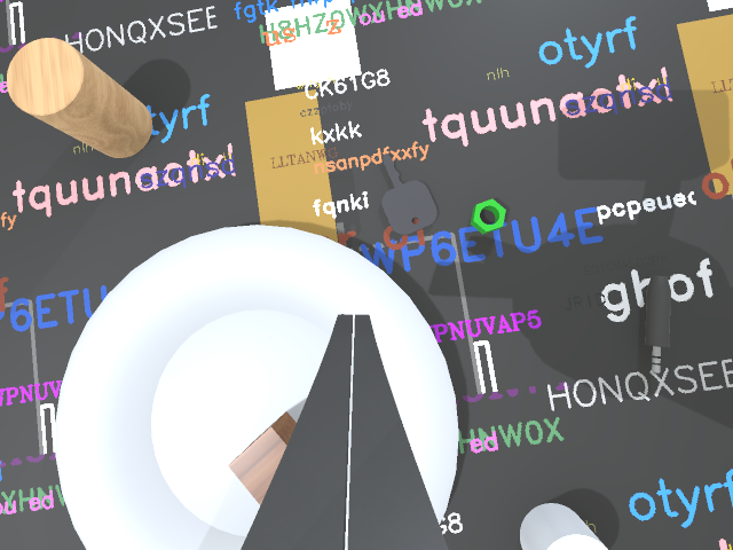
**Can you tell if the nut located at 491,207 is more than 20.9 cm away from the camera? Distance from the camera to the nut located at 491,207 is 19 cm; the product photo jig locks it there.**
No

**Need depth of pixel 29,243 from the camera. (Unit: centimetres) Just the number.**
20.8

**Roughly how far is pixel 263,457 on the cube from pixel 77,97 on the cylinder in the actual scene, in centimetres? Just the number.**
16.9

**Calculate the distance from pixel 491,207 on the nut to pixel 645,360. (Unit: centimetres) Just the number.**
10.2

